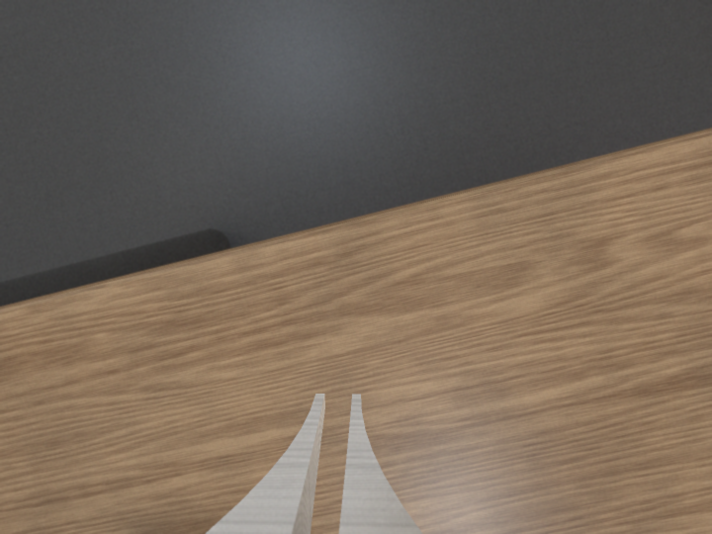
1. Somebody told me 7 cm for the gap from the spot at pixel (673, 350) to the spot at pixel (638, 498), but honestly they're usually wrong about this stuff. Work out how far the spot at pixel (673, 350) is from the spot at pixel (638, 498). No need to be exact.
8 cm
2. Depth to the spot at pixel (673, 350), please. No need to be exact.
25 cm
